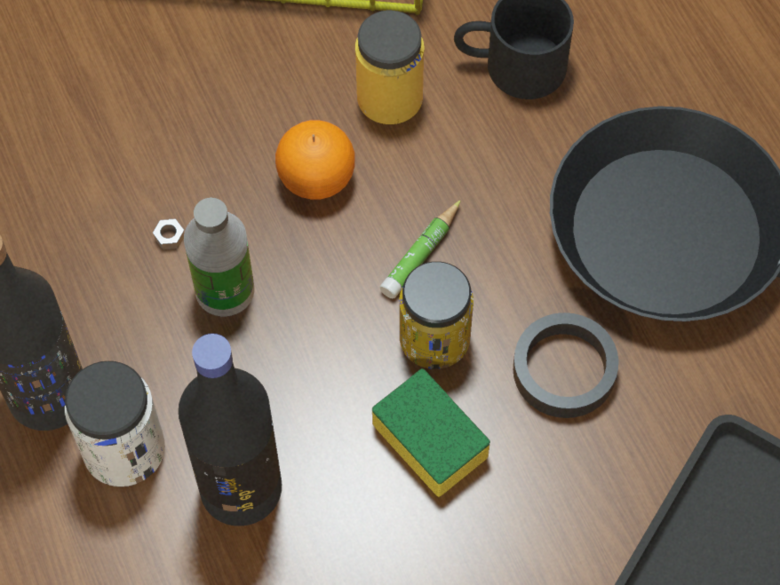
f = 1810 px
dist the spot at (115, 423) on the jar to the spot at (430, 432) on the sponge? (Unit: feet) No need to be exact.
approx. 1 ft
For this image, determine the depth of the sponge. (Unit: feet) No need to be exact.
approx. 5 ft
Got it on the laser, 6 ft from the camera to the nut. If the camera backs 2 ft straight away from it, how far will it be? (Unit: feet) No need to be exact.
8 ft
